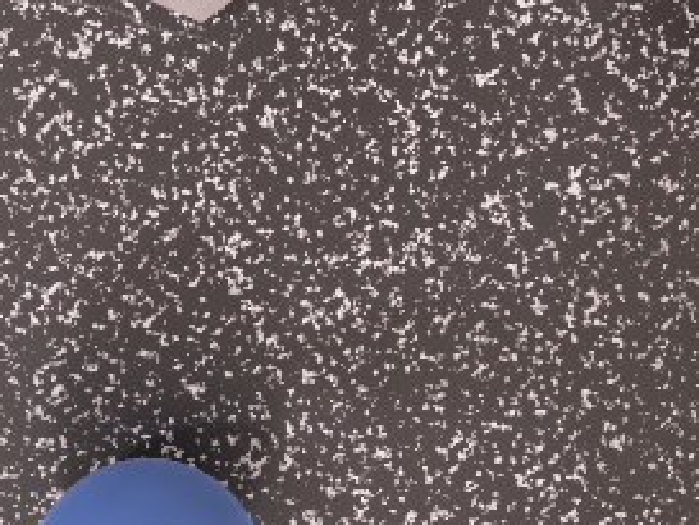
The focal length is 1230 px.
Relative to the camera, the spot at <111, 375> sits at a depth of 0.22 metres.
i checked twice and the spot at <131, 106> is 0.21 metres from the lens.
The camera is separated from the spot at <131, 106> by 0.21 metres.
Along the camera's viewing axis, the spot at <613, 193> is 0.22 metres out.
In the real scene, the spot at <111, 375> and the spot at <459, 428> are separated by 0.06 metres, point to point.
